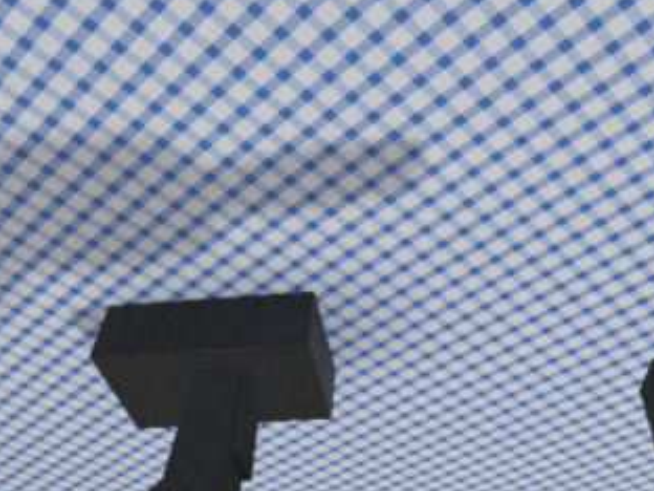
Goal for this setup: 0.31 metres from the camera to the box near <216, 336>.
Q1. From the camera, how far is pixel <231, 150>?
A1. Looks like 0.201 metres.

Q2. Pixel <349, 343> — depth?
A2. About 0.258 metres.

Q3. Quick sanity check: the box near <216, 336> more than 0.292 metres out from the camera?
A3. no

